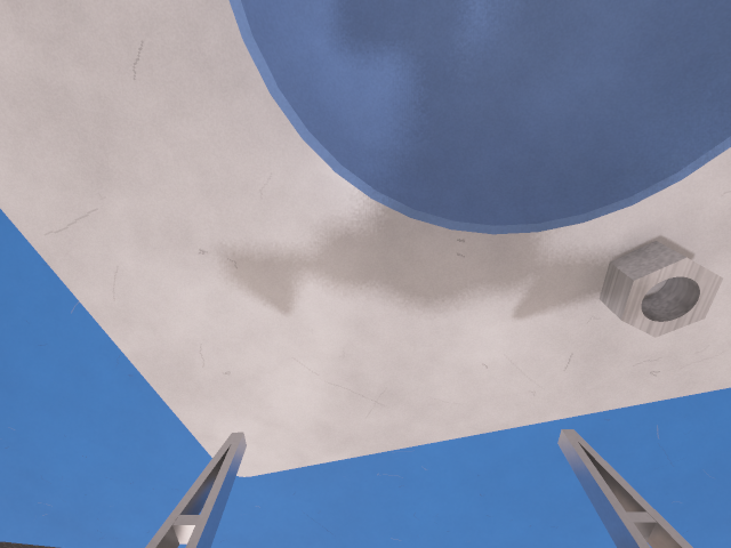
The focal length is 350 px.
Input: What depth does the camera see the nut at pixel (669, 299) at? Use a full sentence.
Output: The range from the camera to the nut at pixel (669, 299) is 0.148 m.
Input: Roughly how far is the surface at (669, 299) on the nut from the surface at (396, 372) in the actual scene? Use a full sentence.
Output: The distance from the surface at (669, 299) on the nut to the surface at (396, 372) is 0.126 m.
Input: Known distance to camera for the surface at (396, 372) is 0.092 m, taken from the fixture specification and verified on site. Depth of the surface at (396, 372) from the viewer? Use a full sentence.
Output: The distance from the camera to the surface at (396, 372) is 0.092 m.
